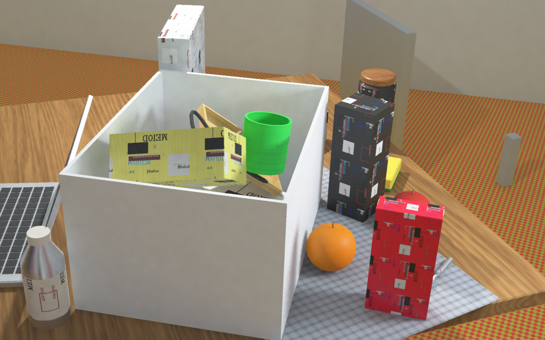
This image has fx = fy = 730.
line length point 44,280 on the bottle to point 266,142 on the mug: 359 millimeters
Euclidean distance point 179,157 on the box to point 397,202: 302 millimeters
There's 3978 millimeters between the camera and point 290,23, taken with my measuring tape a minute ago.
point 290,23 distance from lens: 3978 millimeters
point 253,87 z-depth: 1269 millimeters
